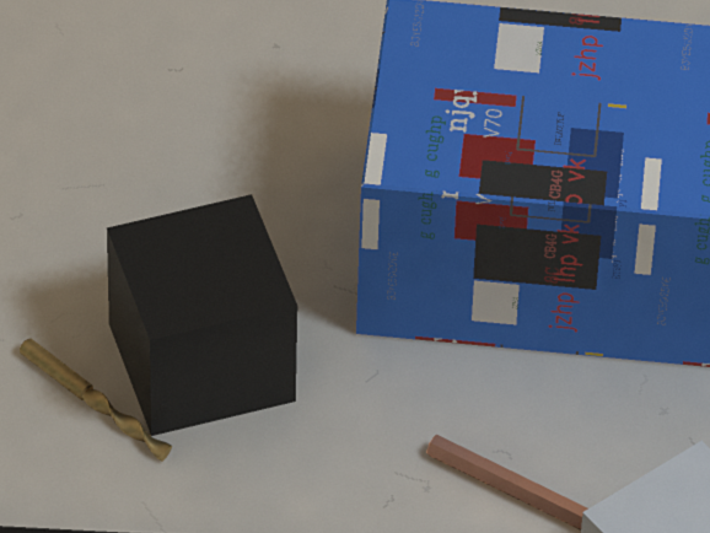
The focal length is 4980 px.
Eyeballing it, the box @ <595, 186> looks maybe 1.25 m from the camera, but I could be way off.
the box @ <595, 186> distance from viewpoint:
1.4 m.
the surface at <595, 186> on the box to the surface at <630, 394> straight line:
0.07 m.
